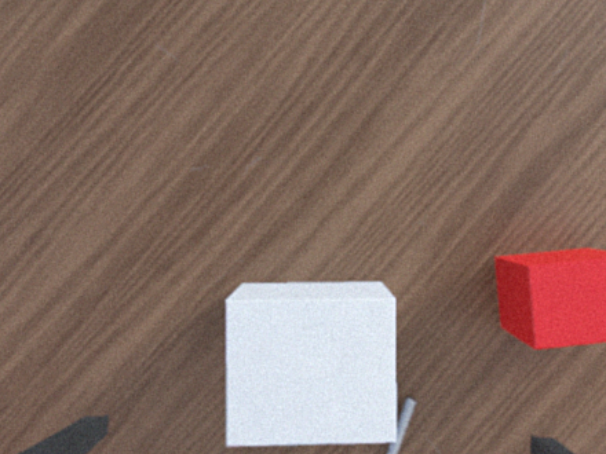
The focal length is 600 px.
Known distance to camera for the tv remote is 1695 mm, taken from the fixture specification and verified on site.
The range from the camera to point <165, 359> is 235 mm.
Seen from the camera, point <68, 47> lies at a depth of 232 mm.
